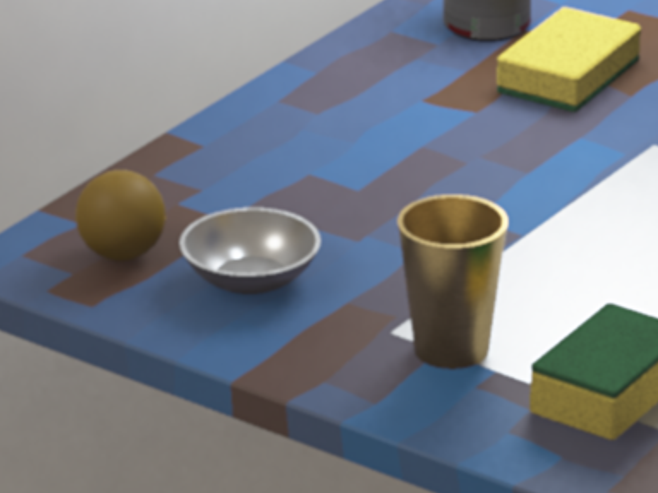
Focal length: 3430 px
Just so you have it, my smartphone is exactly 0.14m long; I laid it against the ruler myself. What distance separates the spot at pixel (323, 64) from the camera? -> 2.83m.
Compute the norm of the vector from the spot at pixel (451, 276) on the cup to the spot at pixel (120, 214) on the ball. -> 0.28m.
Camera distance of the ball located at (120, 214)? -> 2.5m.
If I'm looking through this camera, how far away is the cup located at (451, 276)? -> 2.35m.
